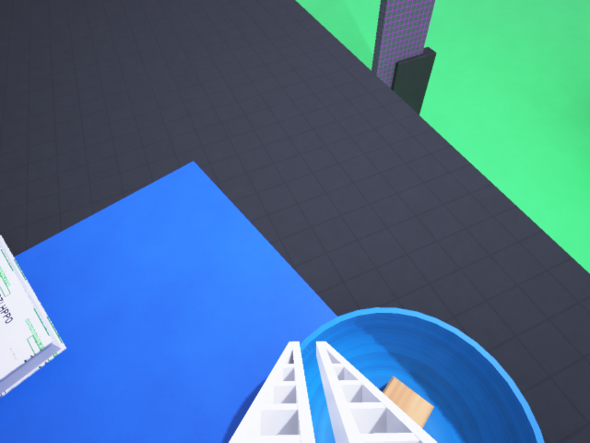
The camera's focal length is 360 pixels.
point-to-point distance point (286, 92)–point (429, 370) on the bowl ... 0.292m.
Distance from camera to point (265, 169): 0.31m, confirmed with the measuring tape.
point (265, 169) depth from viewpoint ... 0.31m.
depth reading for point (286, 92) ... 0.375m.
